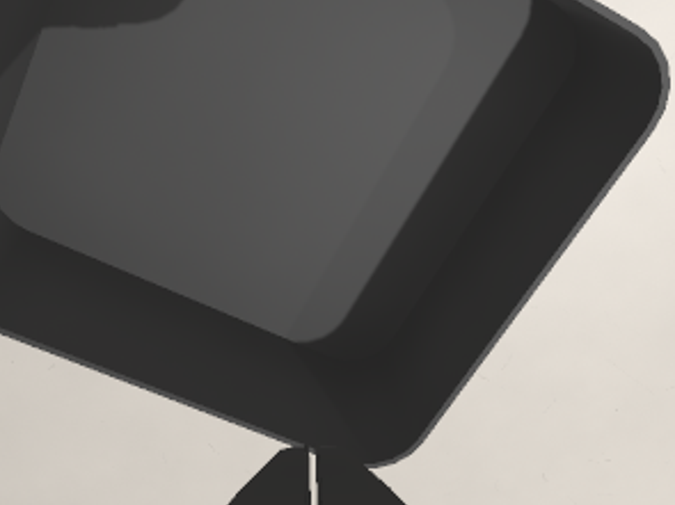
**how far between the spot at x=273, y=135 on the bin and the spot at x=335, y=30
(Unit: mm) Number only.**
41

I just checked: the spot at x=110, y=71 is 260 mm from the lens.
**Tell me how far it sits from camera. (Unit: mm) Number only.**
260

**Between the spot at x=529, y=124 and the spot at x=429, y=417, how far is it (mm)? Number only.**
115

